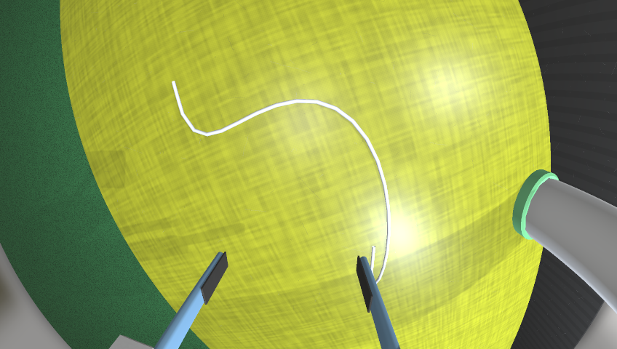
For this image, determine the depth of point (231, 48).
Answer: 17.4 cm
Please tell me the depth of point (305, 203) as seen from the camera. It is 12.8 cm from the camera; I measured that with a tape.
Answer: 12.8 cm
